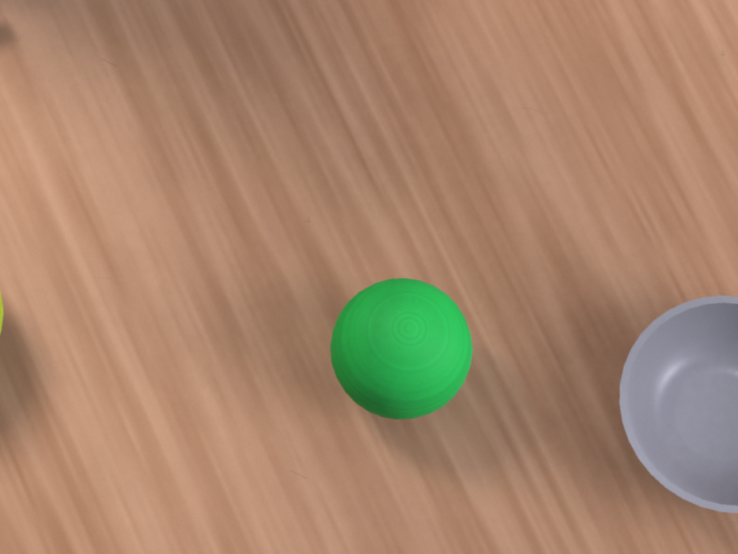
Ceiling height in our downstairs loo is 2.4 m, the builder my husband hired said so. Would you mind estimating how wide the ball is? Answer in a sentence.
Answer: The span of the ball from edge to edge is 0.054 m.
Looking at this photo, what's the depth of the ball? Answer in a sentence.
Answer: The distance between the lens and the ball is 0.99 m.
